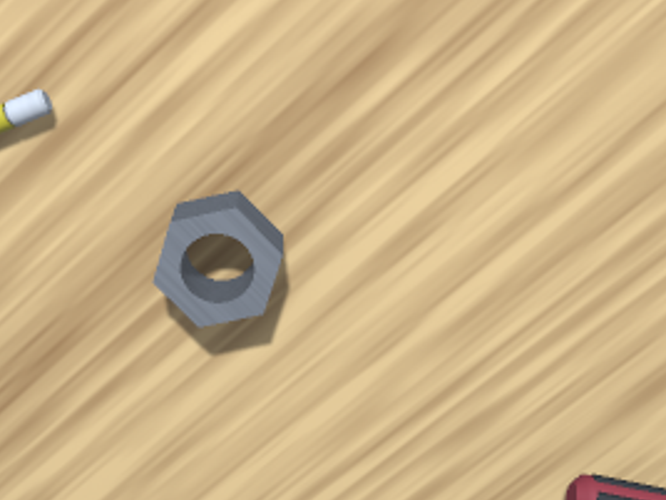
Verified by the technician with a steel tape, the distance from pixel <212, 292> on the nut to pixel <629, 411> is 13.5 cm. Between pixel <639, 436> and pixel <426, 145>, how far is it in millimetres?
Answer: 117
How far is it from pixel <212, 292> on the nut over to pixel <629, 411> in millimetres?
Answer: 135
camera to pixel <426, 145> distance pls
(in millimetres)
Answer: 272
